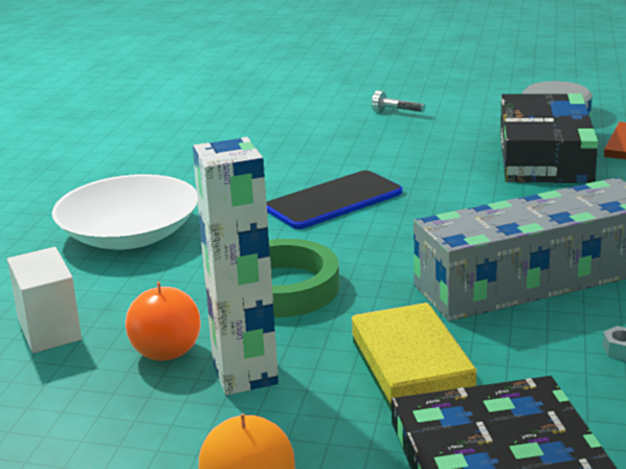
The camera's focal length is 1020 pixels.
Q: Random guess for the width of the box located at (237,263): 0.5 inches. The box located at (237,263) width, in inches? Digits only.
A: 1.9
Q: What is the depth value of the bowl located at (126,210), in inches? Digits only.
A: 42.6
